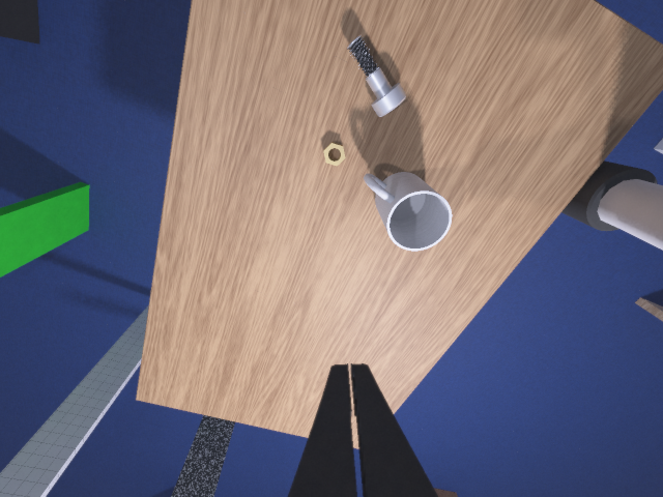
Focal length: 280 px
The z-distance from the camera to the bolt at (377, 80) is 12 inches.
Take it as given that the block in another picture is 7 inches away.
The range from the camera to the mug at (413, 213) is 16 inches.
